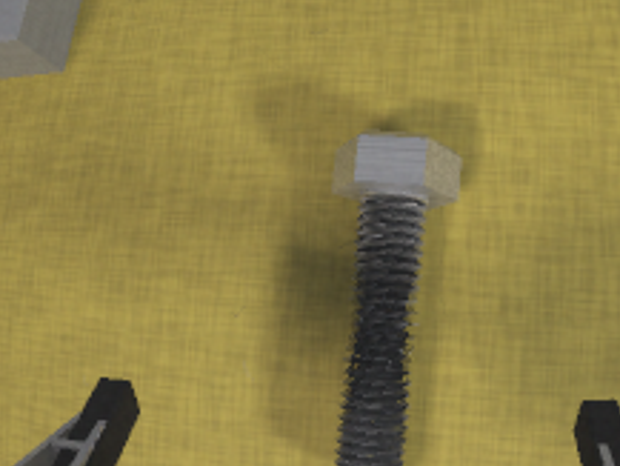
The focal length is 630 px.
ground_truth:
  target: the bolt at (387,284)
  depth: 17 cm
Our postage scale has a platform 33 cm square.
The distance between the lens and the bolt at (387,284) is 17 cm.
